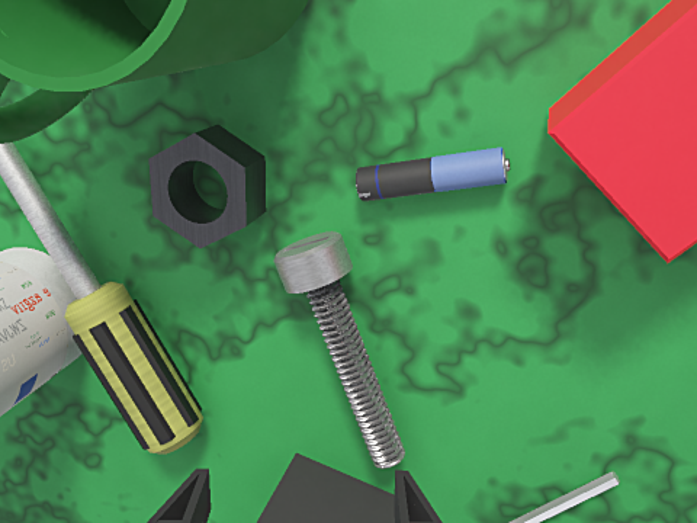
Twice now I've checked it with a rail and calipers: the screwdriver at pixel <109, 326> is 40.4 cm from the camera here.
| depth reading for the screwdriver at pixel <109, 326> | 40.4 cm. |
